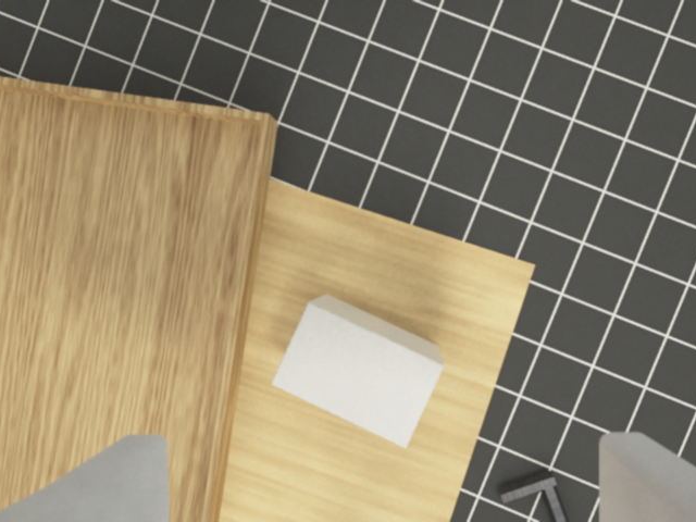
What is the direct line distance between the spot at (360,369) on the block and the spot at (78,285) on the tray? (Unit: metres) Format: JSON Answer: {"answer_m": 0.133}
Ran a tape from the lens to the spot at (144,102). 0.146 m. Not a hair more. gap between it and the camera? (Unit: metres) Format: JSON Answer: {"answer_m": 0.146}
